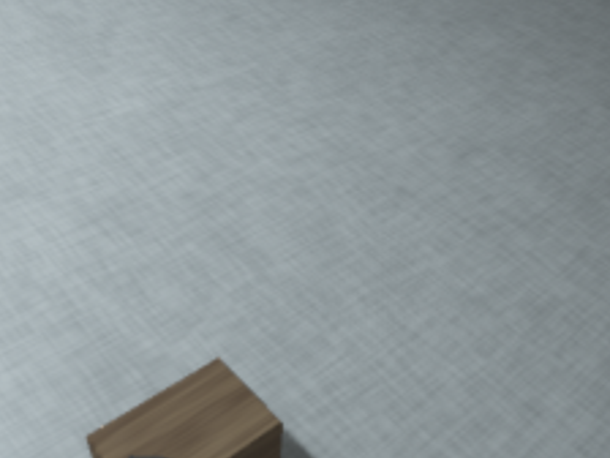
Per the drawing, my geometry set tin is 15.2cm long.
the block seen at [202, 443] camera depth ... 23.5cm
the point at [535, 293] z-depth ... 35.4cm
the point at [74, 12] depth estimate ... 53.3cm
